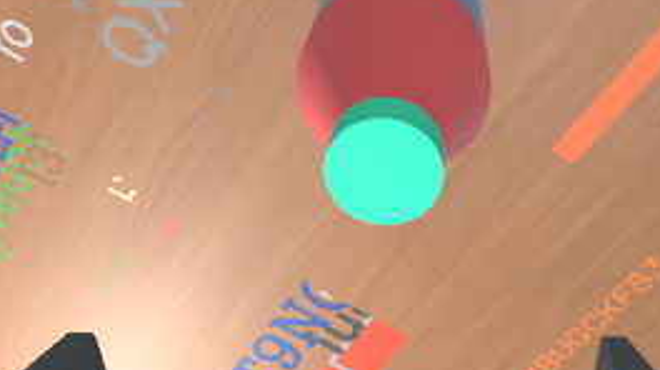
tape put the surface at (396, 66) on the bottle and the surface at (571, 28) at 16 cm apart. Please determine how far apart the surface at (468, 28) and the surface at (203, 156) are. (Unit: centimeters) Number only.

19.5

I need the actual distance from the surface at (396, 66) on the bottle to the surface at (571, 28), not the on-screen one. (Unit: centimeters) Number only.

16

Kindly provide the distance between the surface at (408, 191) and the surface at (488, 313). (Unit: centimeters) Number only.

24.2

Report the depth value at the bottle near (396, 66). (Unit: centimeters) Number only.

20

